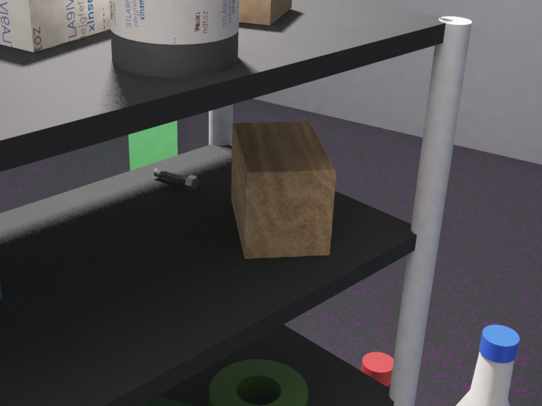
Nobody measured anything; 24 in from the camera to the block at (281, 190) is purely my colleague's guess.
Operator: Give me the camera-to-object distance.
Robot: About 18.7 in.
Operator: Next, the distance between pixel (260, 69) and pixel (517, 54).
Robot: They're about 129.2 in apart.
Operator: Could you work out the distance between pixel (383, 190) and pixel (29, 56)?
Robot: 115.5 in or so.
